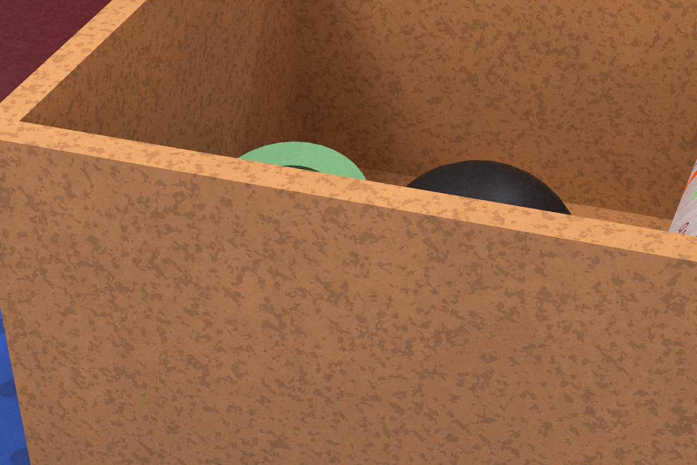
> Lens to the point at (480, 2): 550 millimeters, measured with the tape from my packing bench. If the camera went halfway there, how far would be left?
Going by the figure you gave, it's 275 millimeters.
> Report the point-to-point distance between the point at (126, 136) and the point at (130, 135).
Straight line: 3 millimeters.
